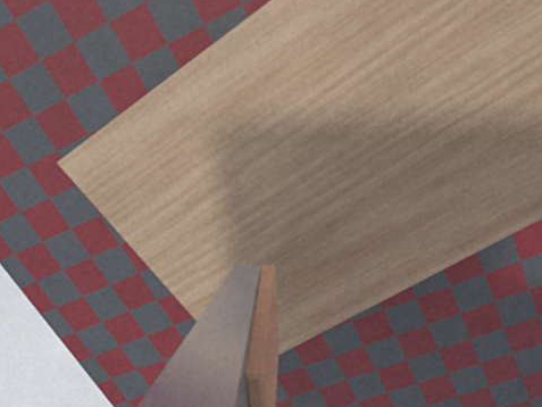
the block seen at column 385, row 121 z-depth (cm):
7.8
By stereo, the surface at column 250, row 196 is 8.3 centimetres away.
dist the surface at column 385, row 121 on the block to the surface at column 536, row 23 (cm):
2.6
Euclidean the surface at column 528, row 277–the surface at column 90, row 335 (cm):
13.5
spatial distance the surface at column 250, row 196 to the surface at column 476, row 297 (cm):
8.5
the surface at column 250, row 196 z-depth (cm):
8.3
